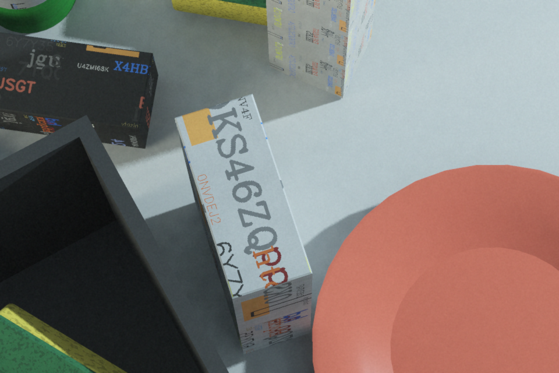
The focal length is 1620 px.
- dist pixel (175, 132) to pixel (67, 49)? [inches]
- around 3.2 inches
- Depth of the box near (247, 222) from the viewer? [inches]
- around 30.9 inches
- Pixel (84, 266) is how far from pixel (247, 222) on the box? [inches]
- around 7.5 inches
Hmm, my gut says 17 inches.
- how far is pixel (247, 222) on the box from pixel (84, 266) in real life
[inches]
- around 7.5 inches
